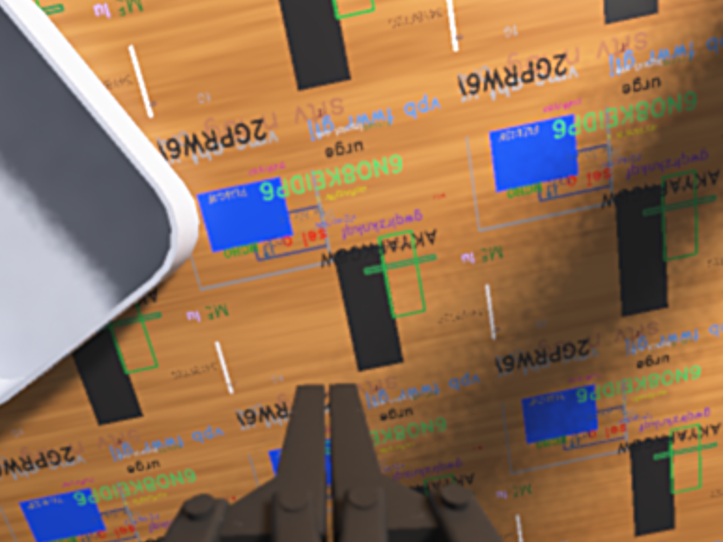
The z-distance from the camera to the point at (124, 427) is 9.9 in.
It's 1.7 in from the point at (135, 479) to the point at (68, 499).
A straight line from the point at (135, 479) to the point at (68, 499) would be 1.7 in long.
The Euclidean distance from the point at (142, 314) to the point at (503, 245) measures 7.9 in.
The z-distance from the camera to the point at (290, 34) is 8.5 in.
